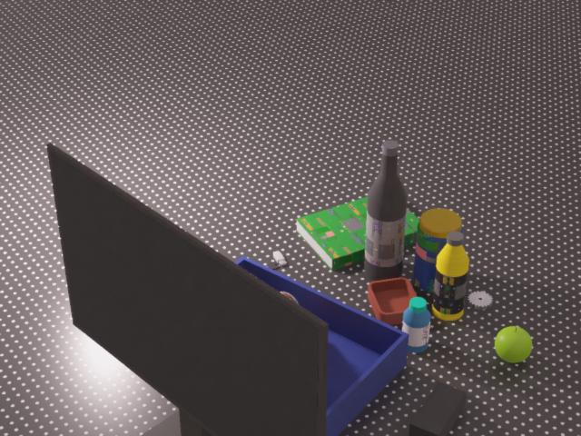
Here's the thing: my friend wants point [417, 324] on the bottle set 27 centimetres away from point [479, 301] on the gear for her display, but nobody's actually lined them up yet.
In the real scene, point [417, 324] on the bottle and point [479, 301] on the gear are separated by 20 centimetres, point to point.
